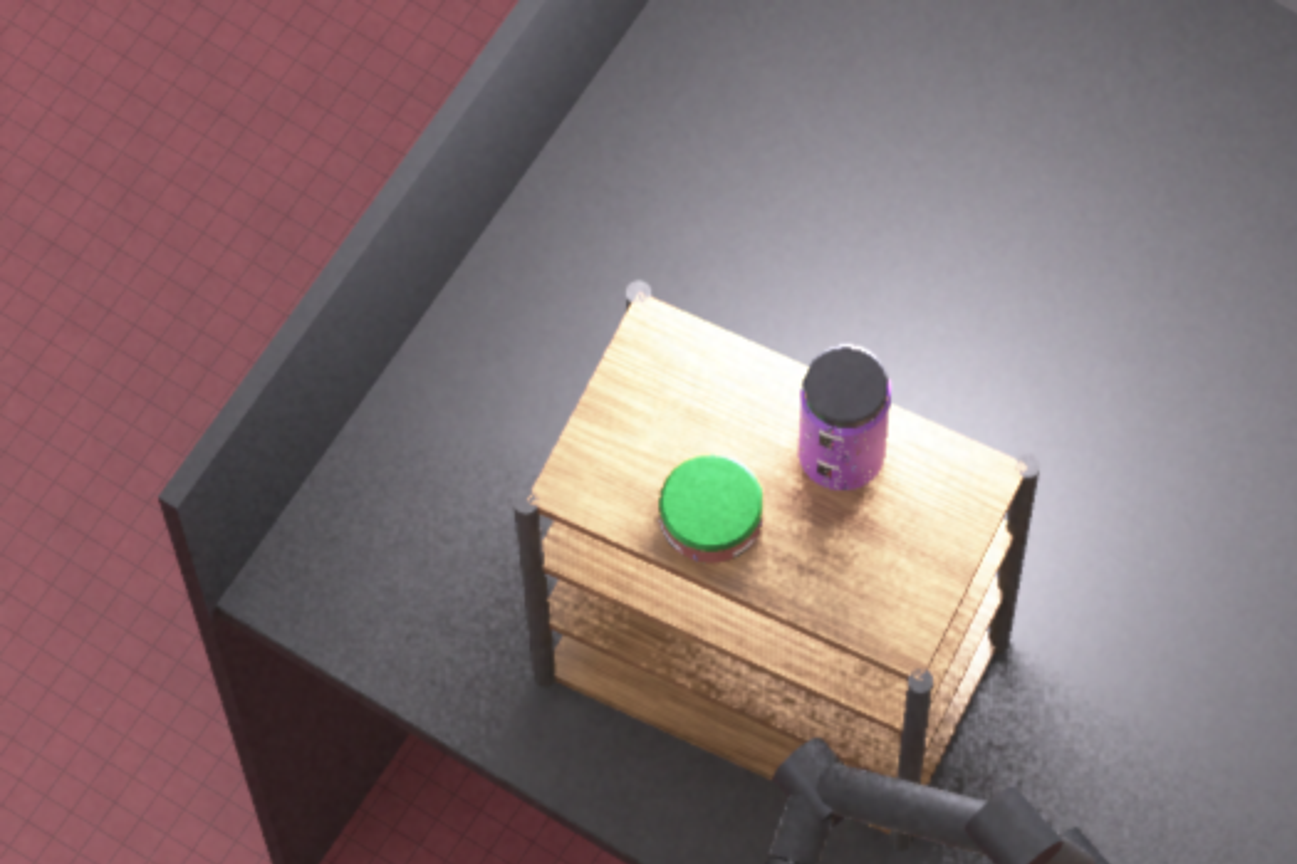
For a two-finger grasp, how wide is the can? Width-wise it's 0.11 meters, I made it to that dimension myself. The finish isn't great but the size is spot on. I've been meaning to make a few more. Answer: 0.11 meters
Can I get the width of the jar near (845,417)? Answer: 0.09 meters
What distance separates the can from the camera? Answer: 4.84 meters
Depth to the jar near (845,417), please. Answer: 4.72 meters
